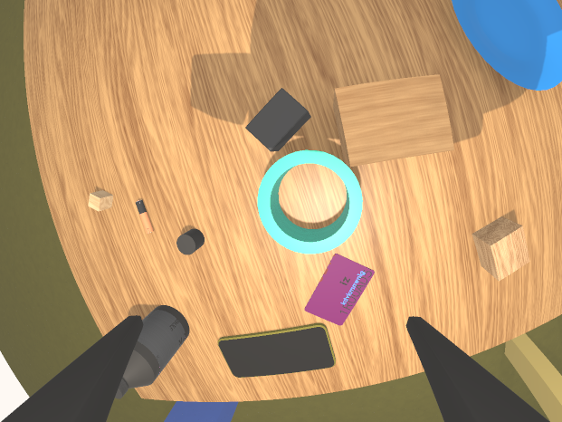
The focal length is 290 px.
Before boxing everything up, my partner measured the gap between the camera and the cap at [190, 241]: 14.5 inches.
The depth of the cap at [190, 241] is 14.5 inches.
